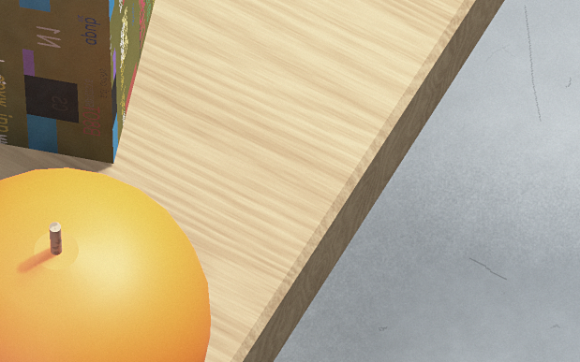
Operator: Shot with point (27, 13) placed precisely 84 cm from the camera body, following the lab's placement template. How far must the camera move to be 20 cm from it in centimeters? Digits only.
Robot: 64
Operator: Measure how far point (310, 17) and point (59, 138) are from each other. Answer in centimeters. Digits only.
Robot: 7.2
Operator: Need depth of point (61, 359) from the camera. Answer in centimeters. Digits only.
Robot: 80.4
